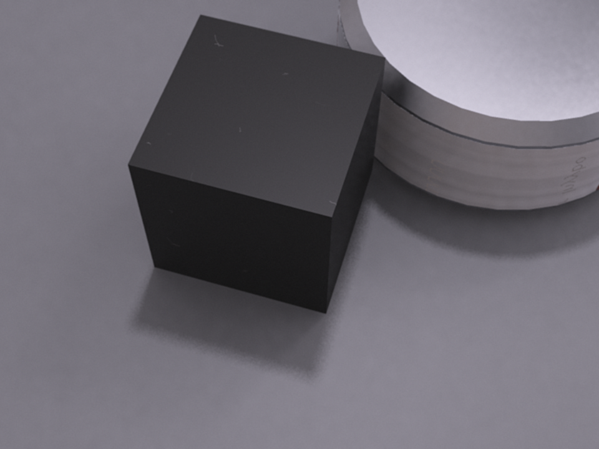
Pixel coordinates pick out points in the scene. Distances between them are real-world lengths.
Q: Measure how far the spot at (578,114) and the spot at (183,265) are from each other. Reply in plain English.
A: About 9.6 centimetres.
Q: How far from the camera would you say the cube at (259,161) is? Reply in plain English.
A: Roughly 19.6 centimetres.
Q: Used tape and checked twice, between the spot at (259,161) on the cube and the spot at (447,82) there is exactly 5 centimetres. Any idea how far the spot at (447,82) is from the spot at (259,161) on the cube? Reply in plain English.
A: 5 centimetres
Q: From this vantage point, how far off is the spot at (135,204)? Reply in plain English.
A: 24 centimetres.
